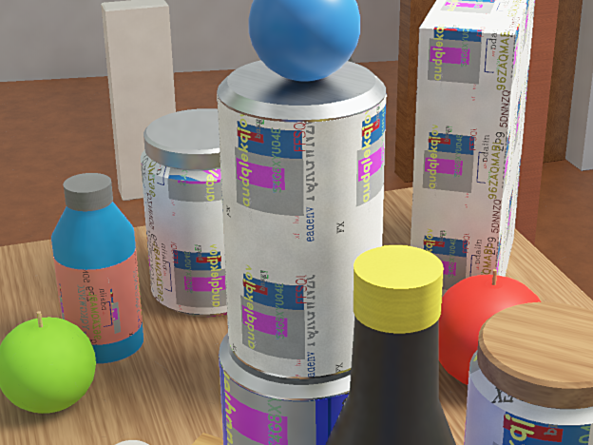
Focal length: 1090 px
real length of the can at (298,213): 12 centimeters
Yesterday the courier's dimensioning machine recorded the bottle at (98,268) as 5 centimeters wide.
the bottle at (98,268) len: 12 centimeters
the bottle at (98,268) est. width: 5 centimeters
